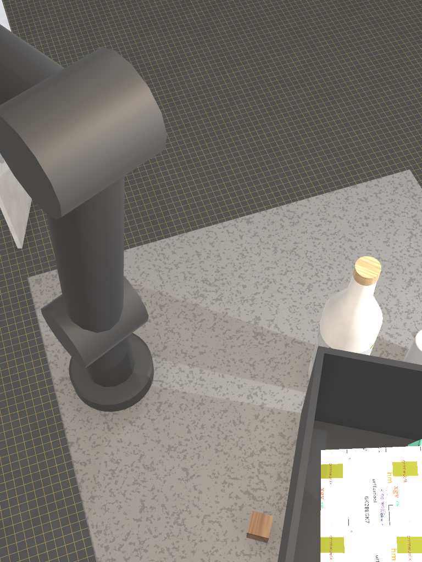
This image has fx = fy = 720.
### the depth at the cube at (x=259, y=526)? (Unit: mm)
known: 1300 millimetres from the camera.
1300 millimetres.

